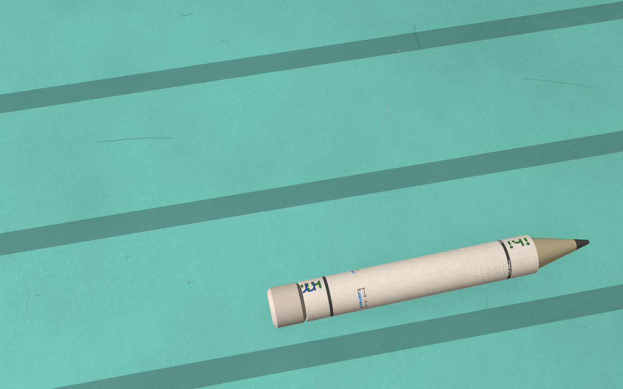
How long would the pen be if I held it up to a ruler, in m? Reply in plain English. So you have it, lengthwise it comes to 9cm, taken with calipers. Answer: It's 0.09 m long.
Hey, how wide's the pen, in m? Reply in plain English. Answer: 0.011 m
